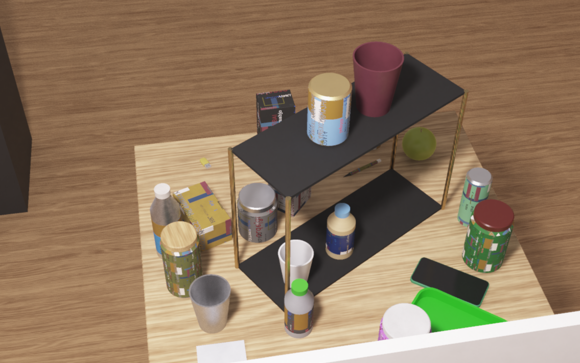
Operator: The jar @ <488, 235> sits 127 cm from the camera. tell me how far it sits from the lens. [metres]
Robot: 1.27
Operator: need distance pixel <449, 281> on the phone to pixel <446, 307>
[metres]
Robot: 0.05
